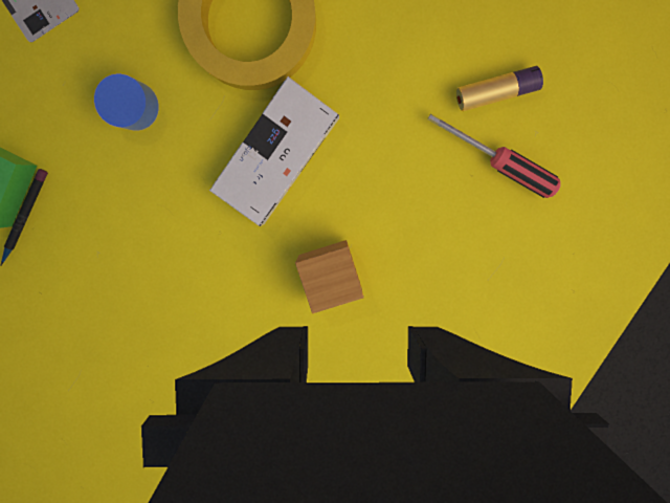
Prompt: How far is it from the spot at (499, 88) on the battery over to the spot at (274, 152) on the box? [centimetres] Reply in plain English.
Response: About 19.9 cm, straight-line.

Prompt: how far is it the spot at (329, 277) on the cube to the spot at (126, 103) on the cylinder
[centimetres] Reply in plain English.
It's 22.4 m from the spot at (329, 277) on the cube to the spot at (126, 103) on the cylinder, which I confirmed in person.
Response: It looks closer to 22.4 cm, so I'd double-check that 22.4 m.

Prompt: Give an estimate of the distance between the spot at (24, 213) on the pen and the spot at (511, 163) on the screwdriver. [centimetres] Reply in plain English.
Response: About 43.8 cm.

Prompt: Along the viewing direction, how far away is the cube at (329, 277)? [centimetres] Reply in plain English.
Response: Looks like 43.7 cm.

